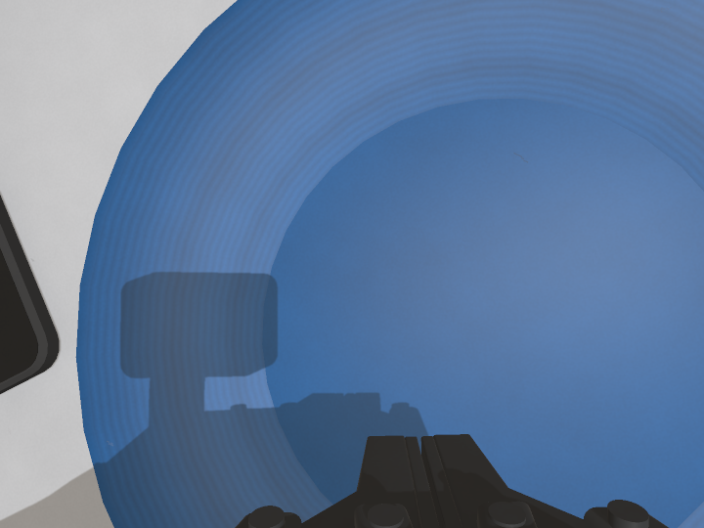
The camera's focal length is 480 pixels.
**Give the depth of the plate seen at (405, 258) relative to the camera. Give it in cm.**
14.1

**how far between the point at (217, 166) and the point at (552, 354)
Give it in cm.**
11.1

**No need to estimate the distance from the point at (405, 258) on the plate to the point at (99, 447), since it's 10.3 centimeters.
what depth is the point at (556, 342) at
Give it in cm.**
13.4

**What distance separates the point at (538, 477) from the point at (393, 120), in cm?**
11

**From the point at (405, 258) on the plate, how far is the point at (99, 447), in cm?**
10.3

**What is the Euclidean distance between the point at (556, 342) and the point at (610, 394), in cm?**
2

